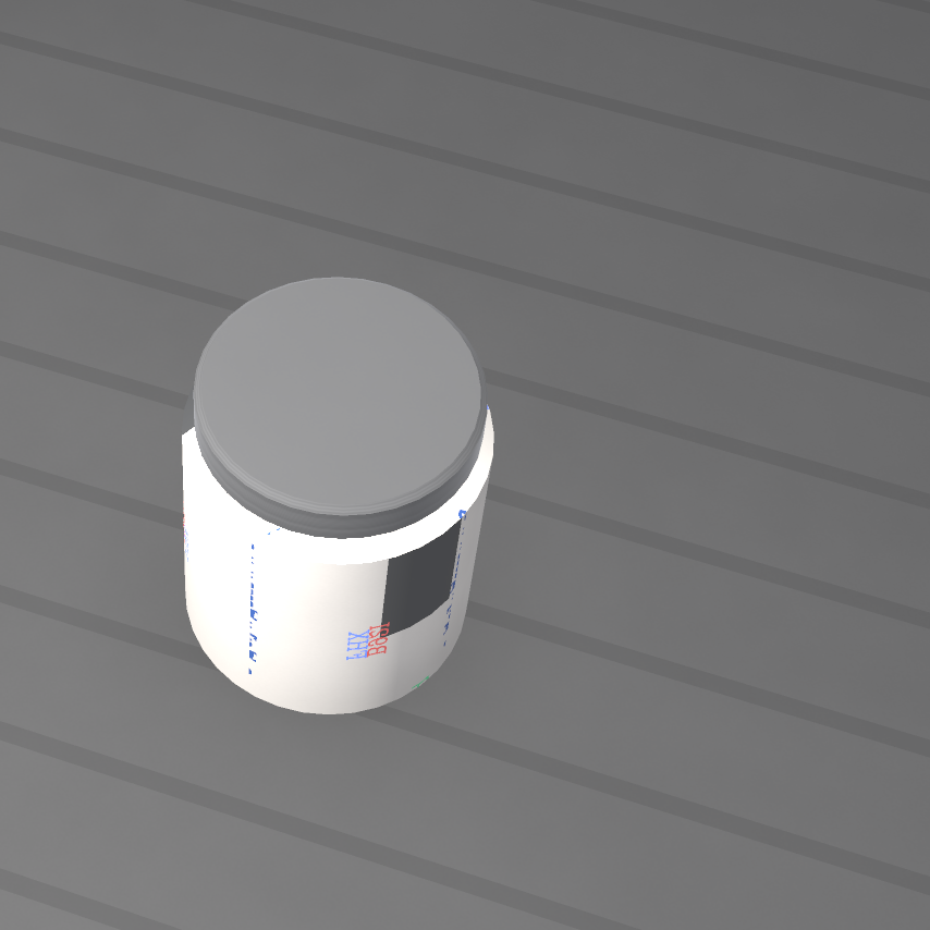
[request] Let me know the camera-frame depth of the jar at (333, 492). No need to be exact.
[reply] About 58 cm.
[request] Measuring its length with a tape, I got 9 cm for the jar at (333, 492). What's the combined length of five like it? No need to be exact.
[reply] 45 cm.
